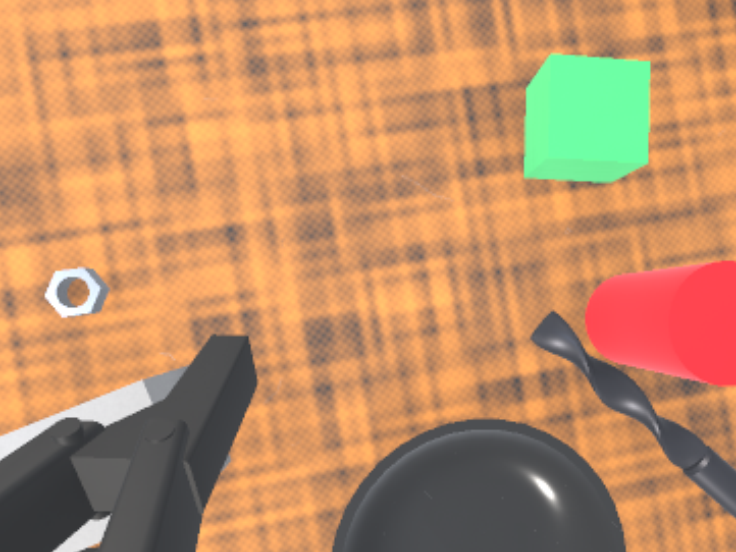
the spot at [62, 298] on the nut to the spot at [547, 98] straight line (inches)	6
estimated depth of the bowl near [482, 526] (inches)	8
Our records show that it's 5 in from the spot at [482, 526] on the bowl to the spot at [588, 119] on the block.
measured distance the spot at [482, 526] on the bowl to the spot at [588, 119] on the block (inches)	5
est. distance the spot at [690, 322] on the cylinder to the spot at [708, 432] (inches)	3
